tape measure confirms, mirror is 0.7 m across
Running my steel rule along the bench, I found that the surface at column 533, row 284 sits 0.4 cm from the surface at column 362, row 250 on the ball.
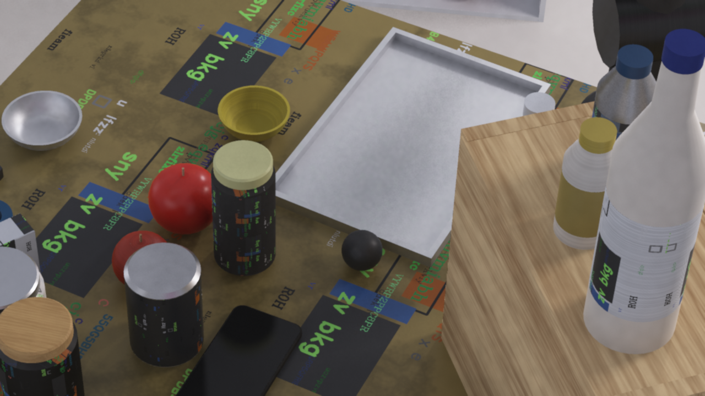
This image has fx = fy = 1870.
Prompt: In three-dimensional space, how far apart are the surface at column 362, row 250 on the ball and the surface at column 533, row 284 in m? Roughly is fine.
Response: It looks closer to 0.4 m, so I'd double-check that 0.4 cm.

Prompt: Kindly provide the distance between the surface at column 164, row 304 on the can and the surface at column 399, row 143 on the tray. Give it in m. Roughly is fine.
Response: 0.4 m

